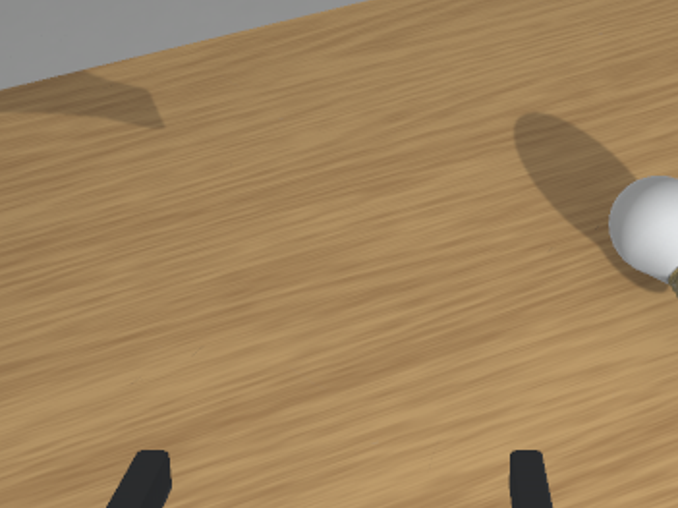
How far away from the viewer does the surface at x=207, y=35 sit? Approximately 1524 mm.
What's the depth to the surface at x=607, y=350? Approximately 291 mm.
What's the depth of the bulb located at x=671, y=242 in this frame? Approximately 277 mm.
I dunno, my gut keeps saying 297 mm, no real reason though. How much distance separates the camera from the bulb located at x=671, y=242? Approximately 277 mm.
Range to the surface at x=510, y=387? Approximately 289 mm.
